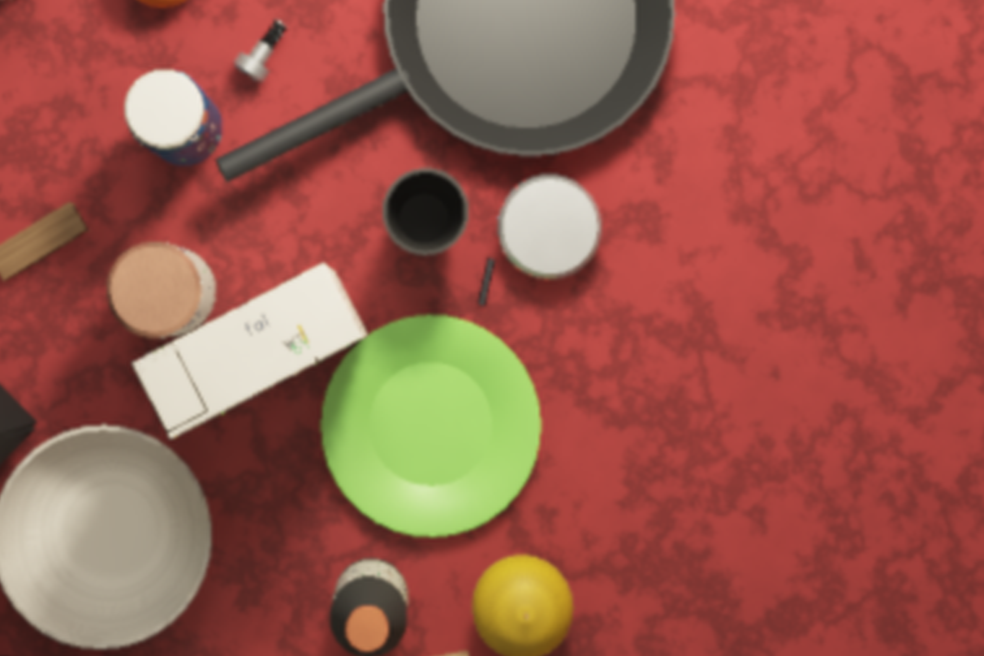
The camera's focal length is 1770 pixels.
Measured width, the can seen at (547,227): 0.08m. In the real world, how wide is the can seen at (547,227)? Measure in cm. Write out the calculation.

Physical size ≈ 8.0 cm (from the question)
No estimate is needed, so the answer is 8.0 cm.
